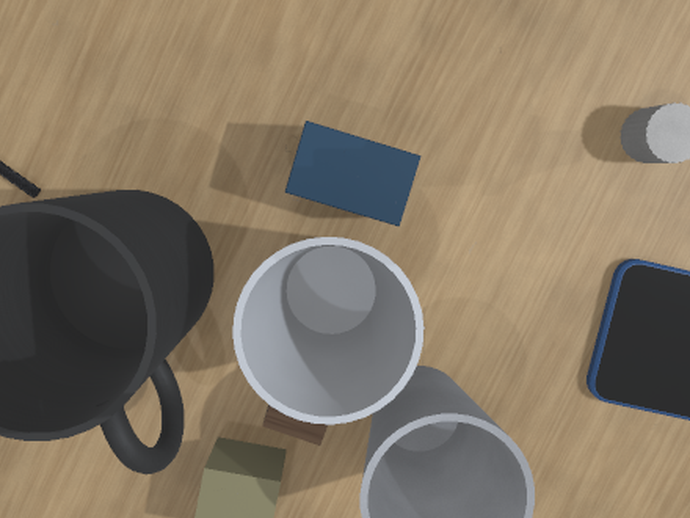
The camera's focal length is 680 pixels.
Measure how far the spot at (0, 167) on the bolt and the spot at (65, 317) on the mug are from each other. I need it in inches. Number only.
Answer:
3.1
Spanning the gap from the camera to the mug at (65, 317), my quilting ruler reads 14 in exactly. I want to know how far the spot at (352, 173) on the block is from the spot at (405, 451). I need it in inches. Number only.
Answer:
6.1
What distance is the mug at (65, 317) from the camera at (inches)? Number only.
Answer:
14
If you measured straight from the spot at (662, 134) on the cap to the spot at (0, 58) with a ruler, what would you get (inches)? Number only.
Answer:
12.9
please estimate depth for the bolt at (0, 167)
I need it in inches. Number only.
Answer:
13.5
